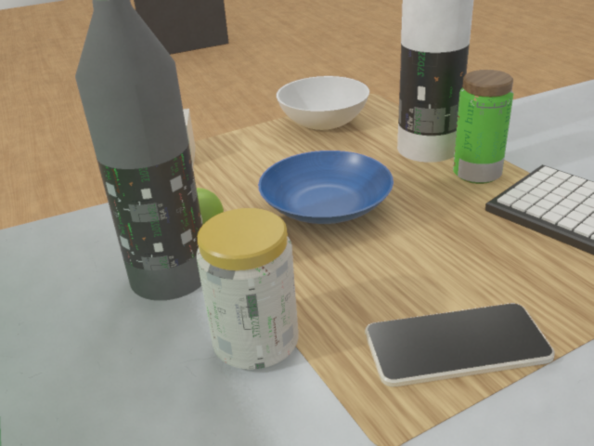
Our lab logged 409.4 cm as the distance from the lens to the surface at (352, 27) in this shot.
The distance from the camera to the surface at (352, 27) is 409.4 cm.
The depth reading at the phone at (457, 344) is 62.8 cm.
